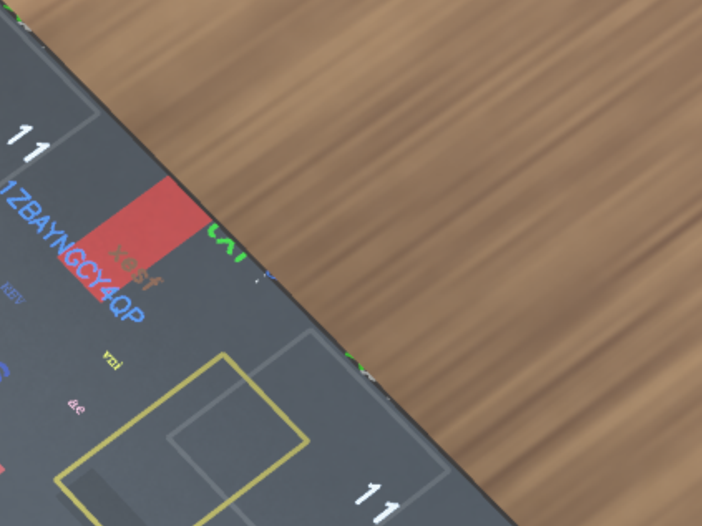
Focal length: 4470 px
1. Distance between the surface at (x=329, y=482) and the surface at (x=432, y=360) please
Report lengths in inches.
From the surface at (x=329, y=482) to the surface at (x=432, y=360) it is 3.5 inches.
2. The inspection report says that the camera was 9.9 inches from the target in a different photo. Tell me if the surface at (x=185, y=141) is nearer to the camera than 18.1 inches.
No.
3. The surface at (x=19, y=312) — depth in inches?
Seen from the camera, the surface at (x=19, y=312) lies at a depth of 18.1 inches.
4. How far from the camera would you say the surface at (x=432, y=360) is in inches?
The range from the camera to the surface at (x=432, y=360) is 21.2 inches.
